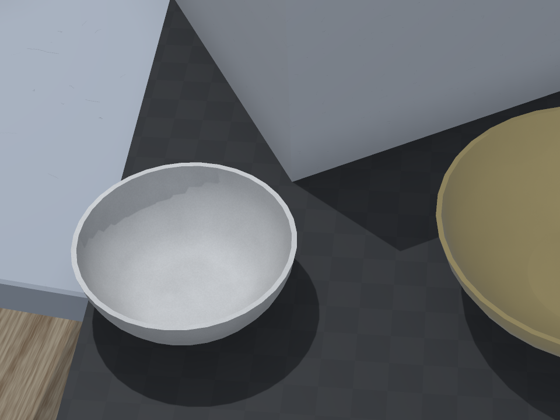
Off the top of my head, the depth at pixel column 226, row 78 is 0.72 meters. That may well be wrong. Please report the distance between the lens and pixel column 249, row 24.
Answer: Around 0.789 meters.
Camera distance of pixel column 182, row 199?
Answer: I'd say 0.771 meters.
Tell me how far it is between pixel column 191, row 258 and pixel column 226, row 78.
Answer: It's about 0.167 meters.
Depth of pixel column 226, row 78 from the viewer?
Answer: Maybe 0.882 meters.
